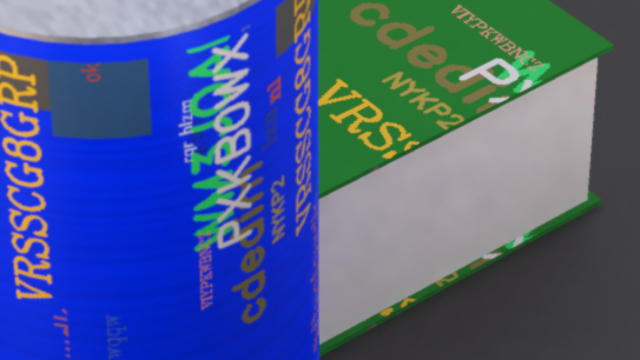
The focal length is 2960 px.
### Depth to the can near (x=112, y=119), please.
35.5 centimetres

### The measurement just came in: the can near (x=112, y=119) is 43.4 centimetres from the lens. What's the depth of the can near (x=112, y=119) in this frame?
43.4 centimetres

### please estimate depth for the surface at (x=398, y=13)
62.4 centimetres

